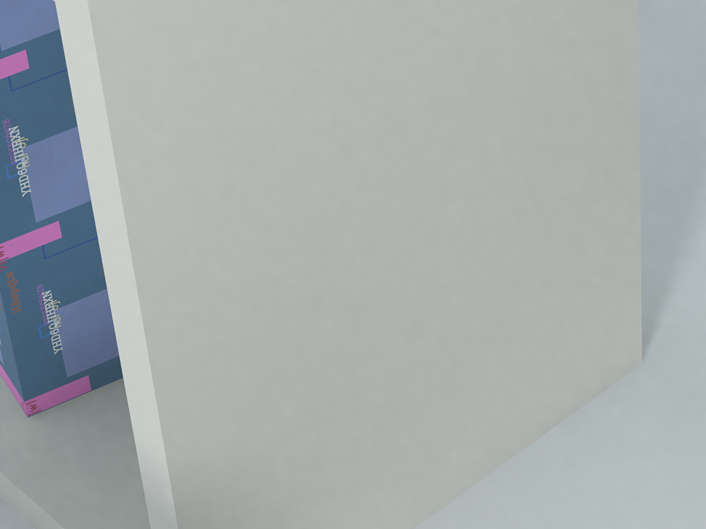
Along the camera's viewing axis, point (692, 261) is 109.3 centimetres out.
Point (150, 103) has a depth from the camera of 81.1 centimetres.
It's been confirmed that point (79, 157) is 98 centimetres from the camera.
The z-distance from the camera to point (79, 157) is 98 centimetres.
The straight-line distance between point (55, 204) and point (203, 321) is 12.7 centimetres.
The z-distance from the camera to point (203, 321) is 87.9 centimetres.
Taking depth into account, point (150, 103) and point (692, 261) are 33.8 centimetres apart.
